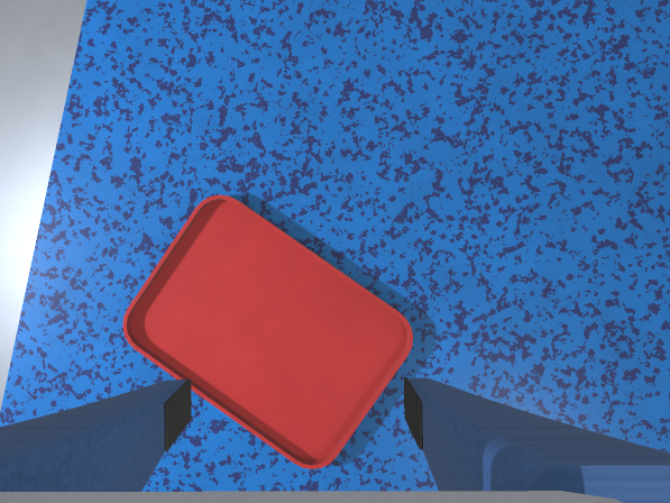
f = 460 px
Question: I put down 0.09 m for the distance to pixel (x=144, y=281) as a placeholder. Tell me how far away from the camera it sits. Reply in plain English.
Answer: 0.35 m from the camera.

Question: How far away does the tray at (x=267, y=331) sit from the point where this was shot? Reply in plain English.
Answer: I'd say 0.34 m.

